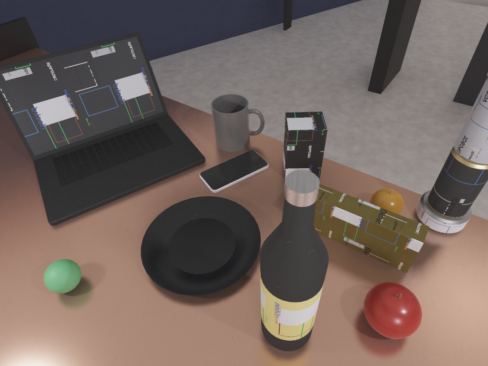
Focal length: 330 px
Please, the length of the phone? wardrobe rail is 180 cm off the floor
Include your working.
Depth ≈ 74.4 cm
Opposite edges: (205, 184), (261, 157)
Span in pixels = sqrt((261 - 205)^2 + (184 - 157)^2) = 62 px
Real span = depth * span in pixels / focal length = 74.4 * 62 / 330 = 14.0 cm
